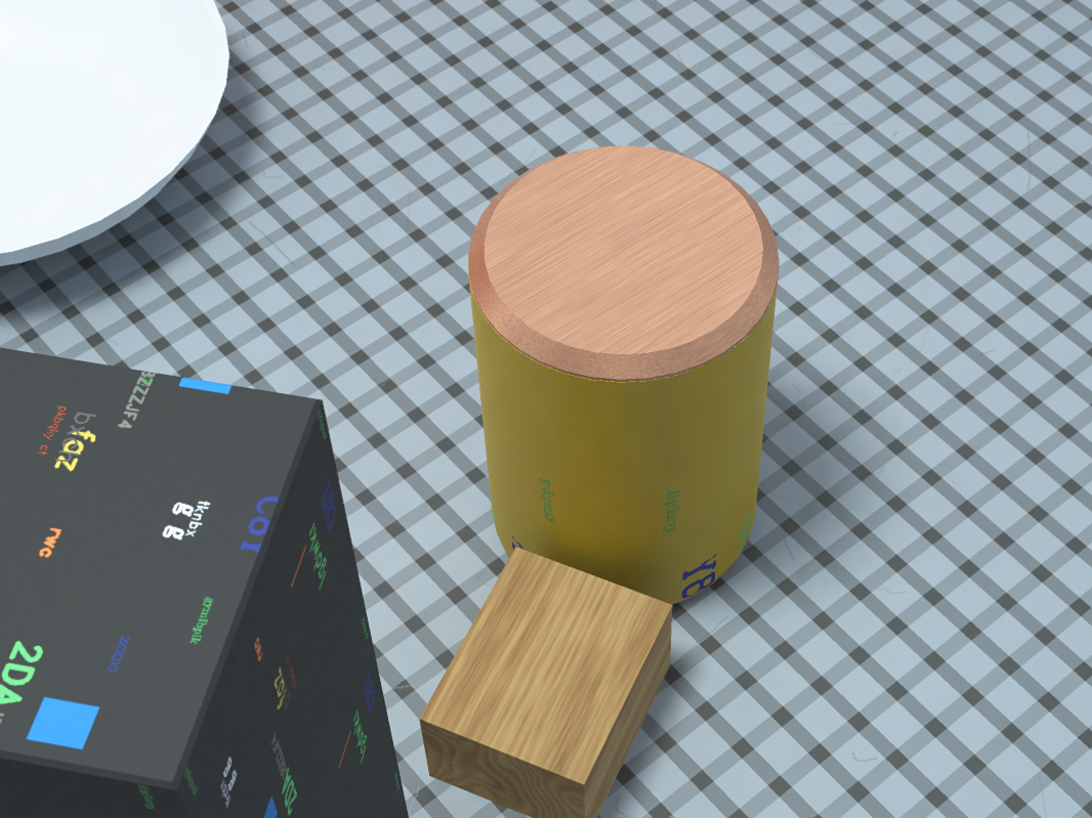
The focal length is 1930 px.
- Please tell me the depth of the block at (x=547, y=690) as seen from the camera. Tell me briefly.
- About 474 millimeters from the camera.
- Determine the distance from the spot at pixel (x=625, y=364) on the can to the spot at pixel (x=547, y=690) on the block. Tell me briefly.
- approx 90 millimeters
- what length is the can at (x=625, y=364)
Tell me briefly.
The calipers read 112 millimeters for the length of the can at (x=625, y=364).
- 112 millimeters.
